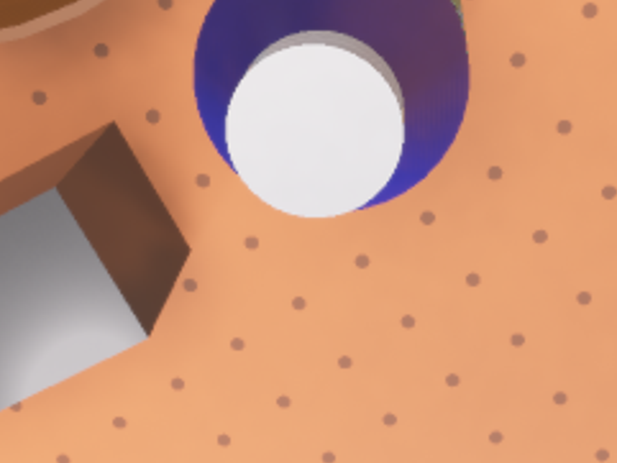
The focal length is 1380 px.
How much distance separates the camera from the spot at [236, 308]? approx. 39.3 cm
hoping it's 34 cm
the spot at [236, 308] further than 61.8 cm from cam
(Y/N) N
